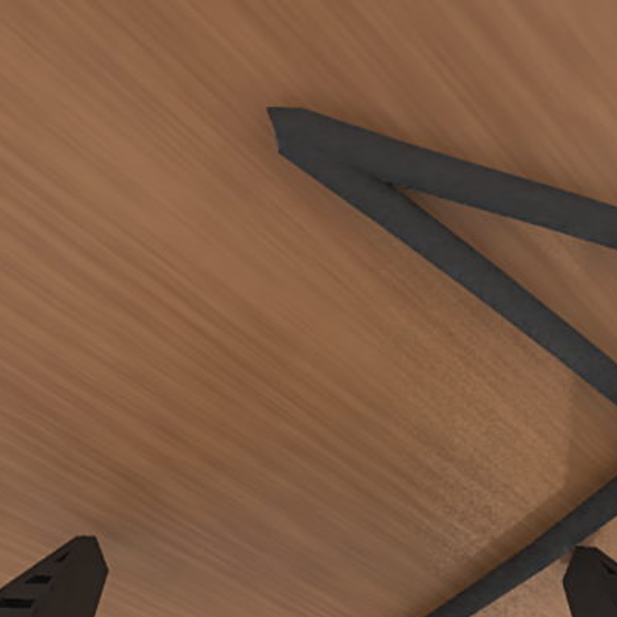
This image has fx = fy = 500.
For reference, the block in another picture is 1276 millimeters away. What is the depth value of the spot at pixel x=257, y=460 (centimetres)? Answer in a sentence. The camera sees the spot at pixel x=257, y=460 at a depth of 10.4 centimeters.
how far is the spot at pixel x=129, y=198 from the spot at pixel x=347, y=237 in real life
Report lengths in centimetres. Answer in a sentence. A straight line from the spot at pixel x=347, y=237 to the spot at pixel x=129, y=198 would be 3.4 centimeters long.
